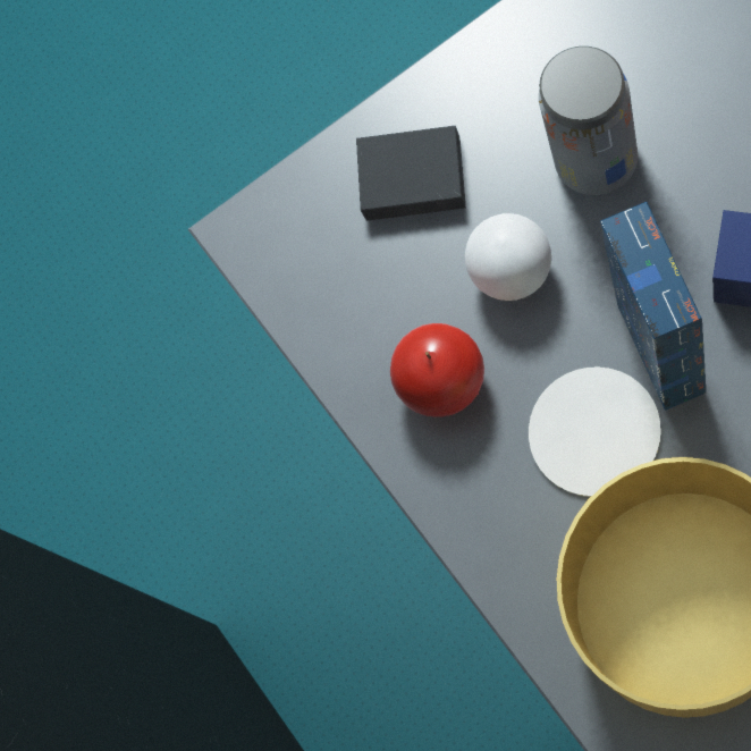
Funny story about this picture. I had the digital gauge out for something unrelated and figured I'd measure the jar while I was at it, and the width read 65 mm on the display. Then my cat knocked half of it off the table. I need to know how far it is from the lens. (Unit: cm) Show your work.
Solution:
True size = 6.5 cm, as given
Edge pixels: (544, 126), (632, 114)
Apparent size = √((632 - 544)² + (126 - 114)²) = 89 px
Focal length ≈ 1590 px
Depth = focal length · true size / apparent size = 1590 · 6.5 / 89 = 116.1 cm
